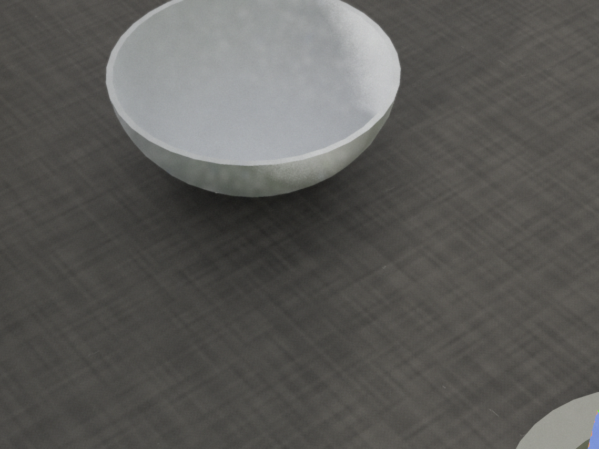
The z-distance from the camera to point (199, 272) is 0.596m.
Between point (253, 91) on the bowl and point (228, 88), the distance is 0.012m.
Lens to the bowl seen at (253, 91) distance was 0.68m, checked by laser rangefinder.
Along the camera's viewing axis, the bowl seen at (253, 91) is 0.68m out.
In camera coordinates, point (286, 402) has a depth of 0.545m.
